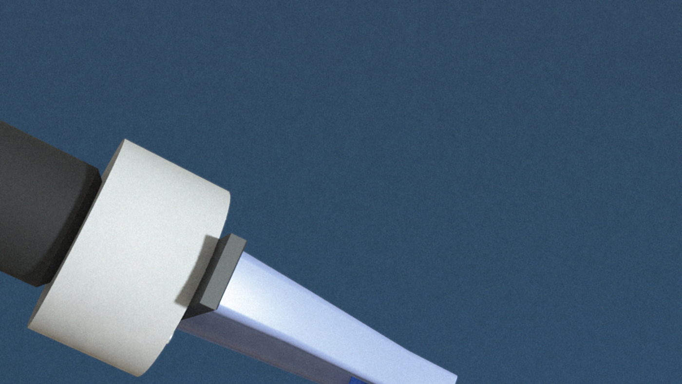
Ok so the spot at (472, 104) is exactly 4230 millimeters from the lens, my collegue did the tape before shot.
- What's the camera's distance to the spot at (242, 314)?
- About 400 millimeters.
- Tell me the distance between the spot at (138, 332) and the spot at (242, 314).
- About 42 millimeters.
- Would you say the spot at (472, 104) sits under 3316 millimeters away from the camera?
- No.
